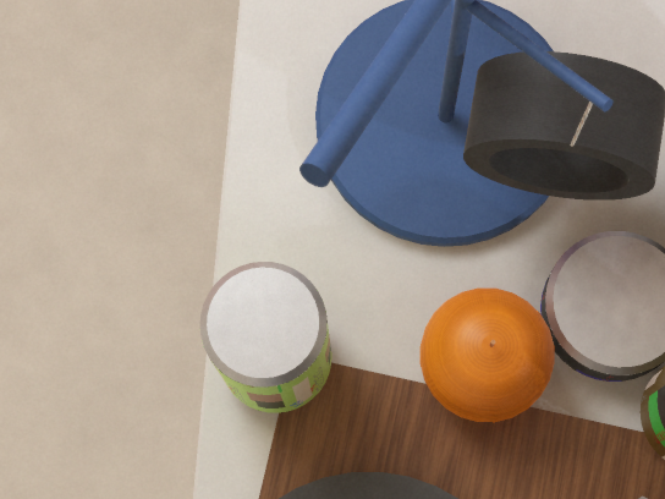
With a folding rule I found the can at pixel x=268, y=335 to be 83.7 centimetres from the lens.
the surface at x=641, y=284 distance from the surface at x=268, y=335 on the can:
24 centimetres
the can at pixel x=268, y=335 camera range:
83.7 centimetres
